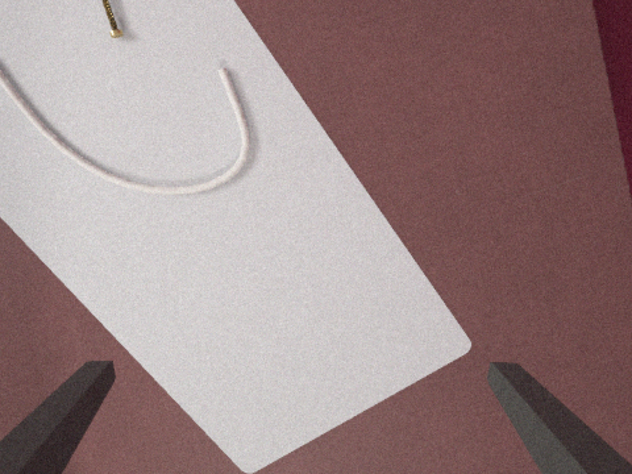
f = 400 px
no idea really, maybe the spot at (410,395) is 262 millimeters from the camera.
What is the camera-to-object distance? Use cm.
I'd estimate 31.9 cm.
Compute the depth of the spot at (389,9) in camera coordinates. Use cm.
Depth: 24 cm.
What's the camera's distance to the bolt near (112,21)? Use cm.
The camera is 23 cm from the bolt near (112,21).
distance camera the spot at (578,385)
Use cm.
Around 32 cm.
